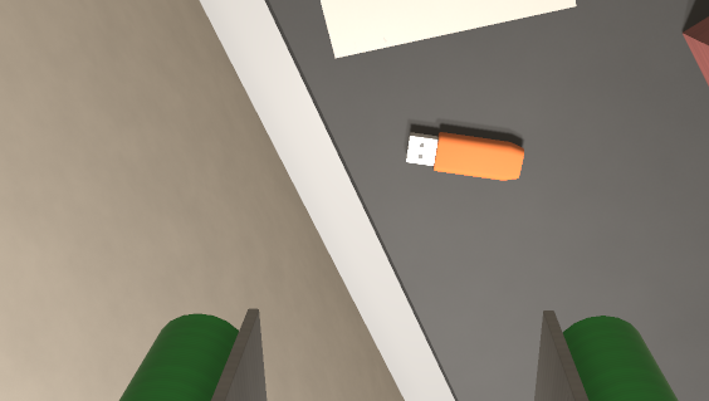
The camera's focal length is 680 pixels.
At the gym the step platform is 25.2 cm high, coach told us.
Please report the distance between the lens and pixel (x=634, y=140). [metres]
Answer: The camera is 0.278 metres from pixel (x=634, y=140).
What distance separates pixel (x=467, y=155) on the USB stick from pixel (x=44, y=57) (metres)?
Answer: Around 0.578 metres, point to point.
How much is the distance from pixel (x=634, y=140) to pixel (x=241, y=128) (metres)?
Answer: I'd say 0.929 metres.
